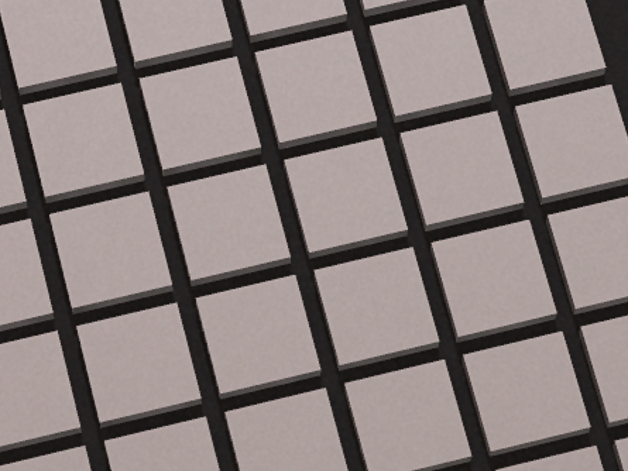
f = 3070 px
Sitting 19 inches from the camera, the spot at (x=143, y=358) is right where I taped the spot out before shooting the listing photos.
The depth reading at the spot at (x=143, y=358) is 19 inches.
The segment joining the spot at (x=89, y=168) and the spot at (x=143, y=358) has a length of 1.3 inches.
